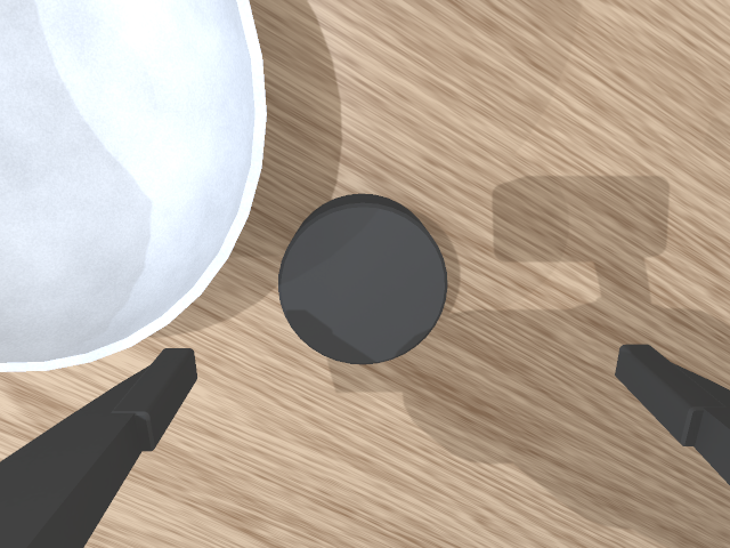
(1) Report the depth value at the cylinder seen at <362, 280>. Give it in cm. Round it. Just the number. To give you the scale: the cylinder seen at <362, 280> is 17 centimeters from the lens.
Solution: 17
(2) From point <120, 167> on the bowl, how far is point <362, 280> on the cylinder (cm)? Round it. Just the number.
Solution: 10
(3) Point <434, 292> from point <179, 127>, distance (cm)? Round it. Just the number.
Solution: 11
